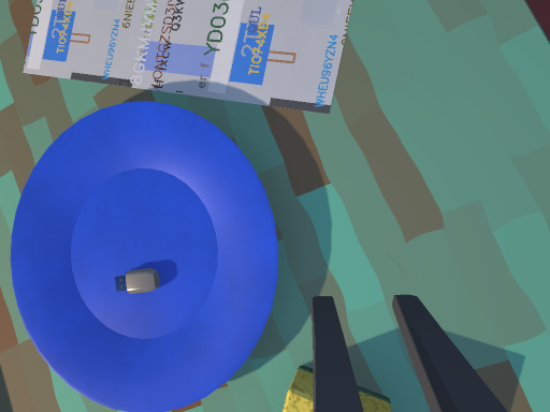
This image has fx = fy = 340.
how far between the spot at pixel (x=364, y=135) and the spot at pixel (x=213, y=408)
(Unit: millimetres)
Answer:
They're about 236 mm apart.
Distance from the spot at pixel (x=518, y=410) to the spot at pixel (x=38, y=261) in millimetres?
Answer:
Looks like 376 mm.
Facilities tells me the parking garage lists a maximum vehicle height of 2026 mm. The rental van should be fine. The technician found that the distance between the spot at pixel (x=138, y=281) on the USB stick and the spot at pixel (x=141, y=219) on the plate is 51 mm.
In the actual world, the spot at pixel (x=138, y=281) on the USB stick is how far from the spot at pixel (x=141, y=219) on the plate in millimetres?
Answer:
It comes to 51 mm.
